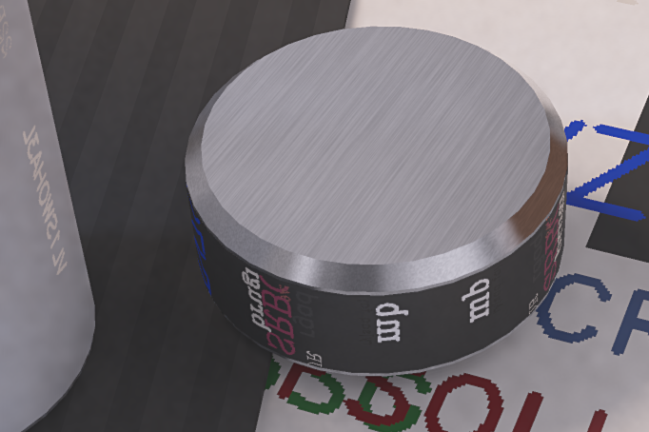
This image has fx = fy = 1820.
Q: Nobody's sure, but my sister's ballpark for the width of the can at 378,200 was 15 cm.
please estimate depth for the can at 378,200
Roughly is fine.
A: 39 cm.
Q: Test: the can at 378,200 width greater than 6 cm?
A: Yep.
